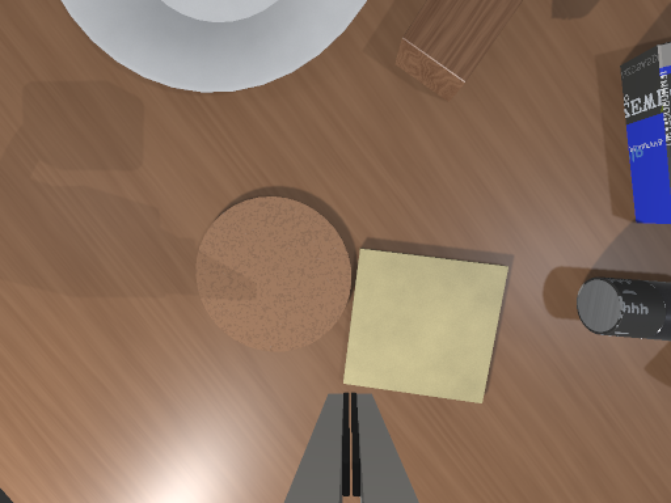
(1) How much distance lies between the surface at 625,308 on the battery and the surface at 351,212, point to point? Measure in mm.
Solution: 155
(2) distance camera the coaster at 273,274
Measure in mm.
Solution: 197
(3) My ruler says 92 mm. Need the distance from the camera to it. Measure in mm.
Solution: 92
